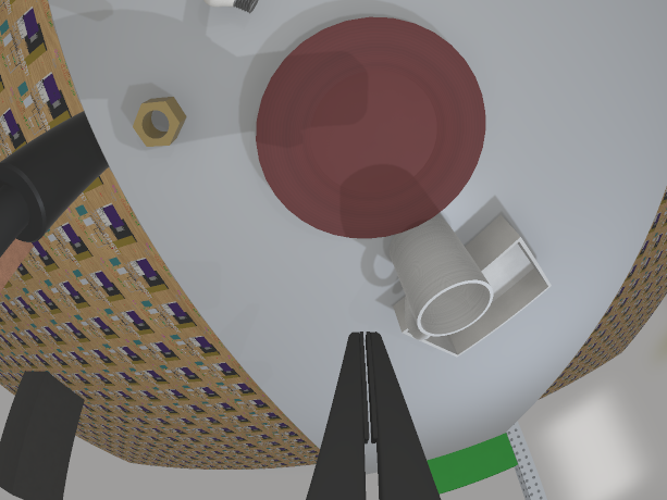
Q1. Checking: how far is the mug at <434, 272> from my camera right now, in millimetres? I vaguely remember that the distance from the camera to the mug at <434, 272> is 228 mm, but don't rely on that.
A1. Roughly 223 mm from the viewpoint.

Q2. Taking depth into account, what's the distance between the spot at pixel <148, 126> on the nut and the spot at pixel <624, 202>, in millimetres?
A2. Roughly 561 mm in a straight line.

